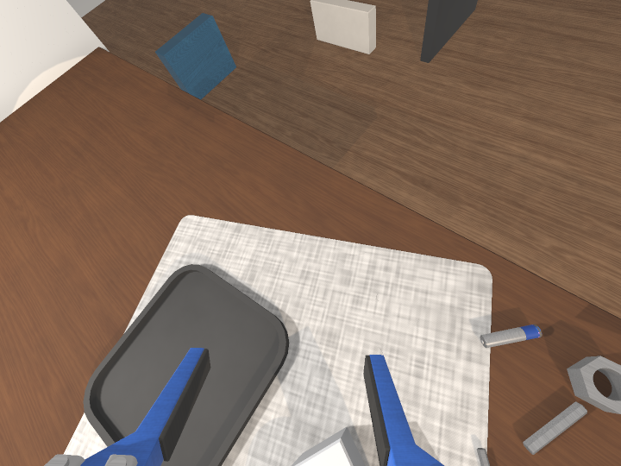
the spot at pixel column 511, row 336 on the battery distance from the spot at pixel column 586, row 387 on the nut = 0.052m.
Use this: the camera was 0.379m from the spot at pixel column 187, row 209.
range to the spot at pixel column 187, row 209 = 0.379m.
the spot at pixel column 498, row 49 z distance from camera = 1.651m.
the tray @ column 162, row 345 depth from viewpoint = 0.299m.
